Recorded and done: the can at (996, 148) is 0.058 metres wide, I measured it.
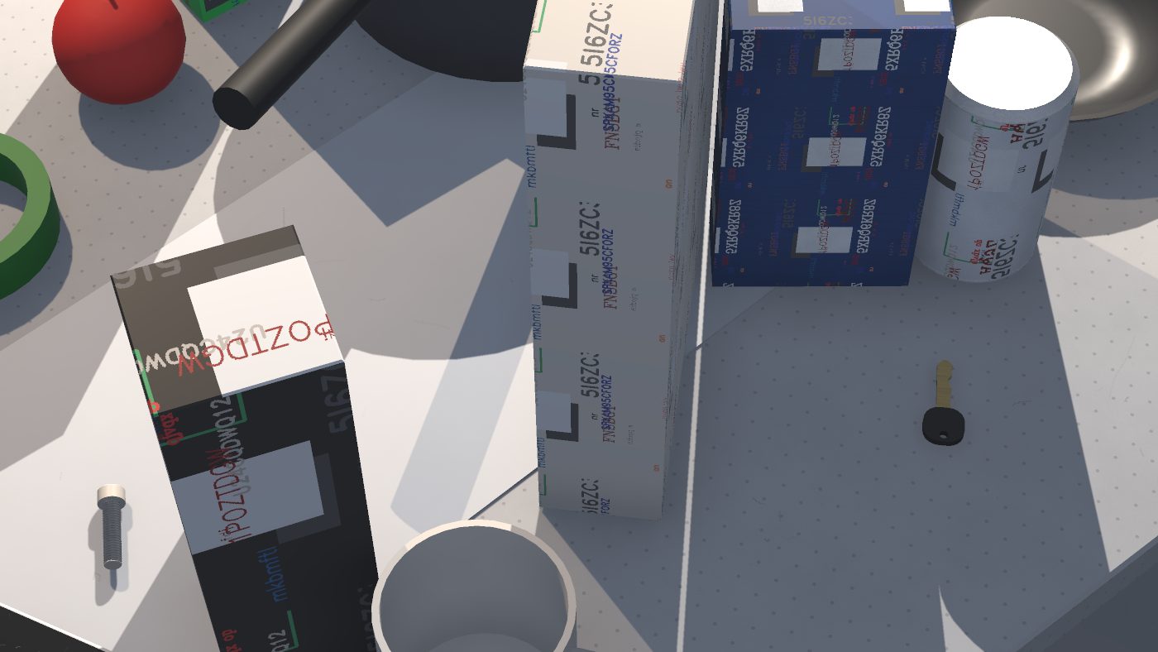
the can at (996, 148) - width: 0.058 metres
